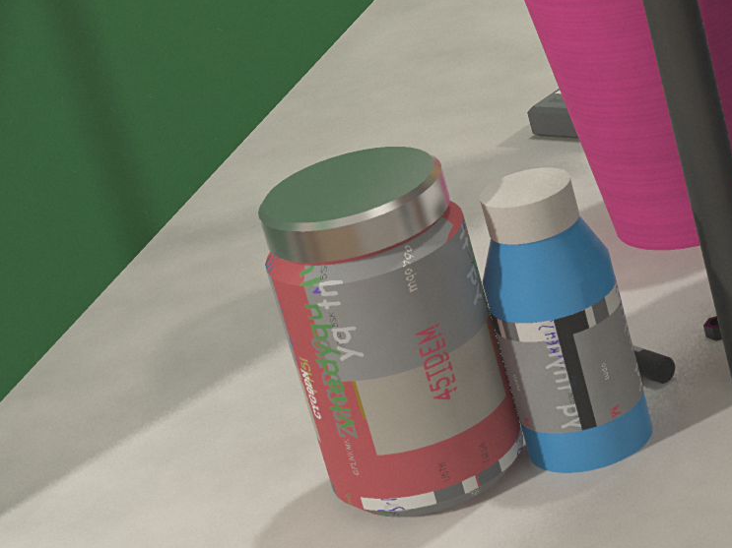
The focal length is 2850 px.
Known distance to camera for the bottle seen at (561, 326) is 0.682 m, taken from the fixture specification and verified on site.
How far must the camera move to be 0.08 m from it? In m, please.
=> 0.602 m
